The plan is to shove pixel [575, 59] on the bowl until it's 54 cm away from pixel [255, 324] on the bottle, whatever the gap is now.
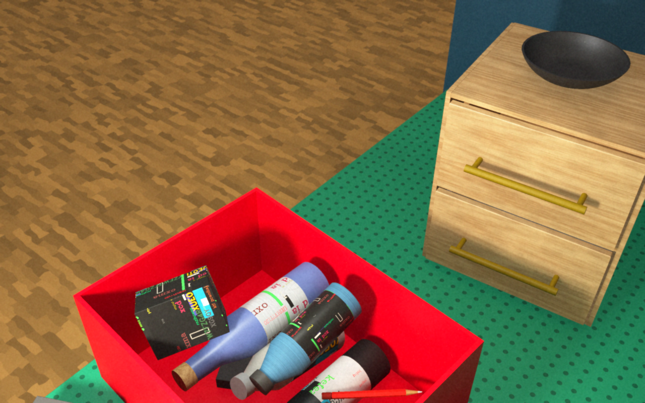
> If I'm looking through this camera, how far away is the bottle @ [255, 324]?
Roughly 83 cm
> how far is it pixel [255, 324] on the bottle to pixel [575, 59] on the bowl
Roughly 60 cm
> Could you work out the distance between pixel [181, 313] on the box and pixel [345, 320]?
Roughly 20 cm
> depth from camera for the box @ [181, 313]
Roughly 79 cm
